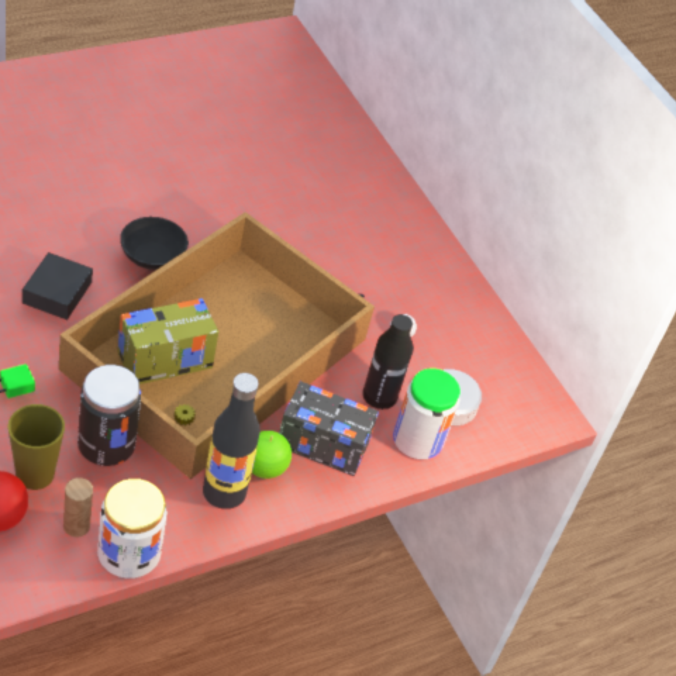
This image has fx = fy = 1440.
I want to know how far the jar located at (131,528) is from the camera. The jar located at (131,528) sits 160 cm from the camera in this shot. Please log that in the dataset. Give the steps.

Distance from the camera ≈ 160.0 cm (given)
So the depth is 160.0 cm.
